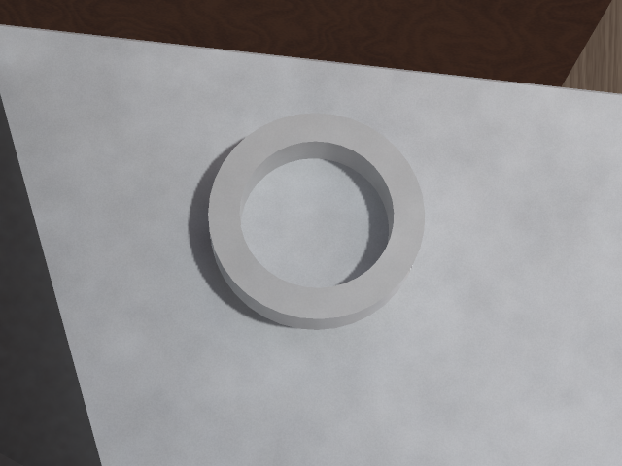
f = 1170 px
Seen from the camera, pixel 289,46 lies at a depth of 108cm.
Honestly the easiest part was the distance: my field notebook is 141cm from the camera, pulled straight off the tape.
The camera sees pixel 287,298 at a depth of 56cm.
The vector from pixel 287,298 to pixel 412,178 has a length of 9cm.
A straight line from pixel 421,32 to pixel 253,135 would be 48cm long.
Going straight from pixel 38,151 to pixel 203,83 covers 9cm.
